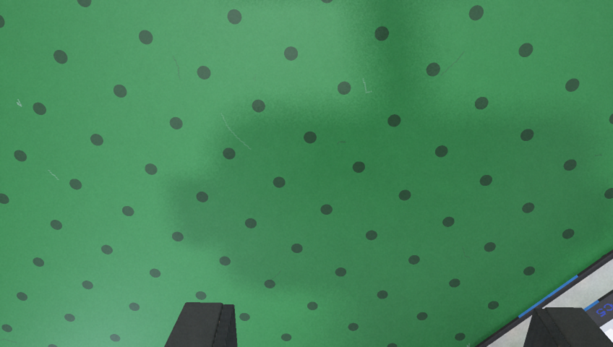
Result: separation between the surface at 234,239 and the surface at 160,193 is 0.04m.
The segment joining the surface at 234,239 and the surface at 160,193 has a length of 0.04m.
